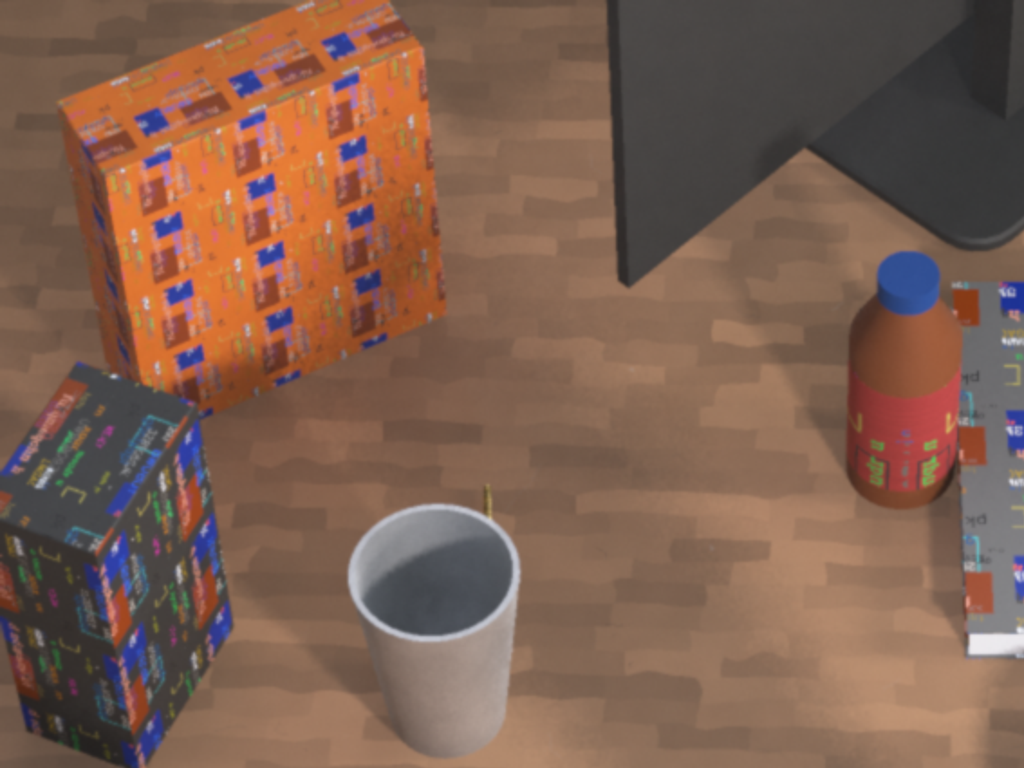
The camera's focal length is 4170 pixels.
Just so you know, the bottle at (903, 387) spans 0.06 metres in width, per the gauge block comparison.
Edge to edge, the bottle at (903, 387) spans 0.06 metres.
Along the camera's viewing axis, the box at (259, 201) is 2.25 metres out.
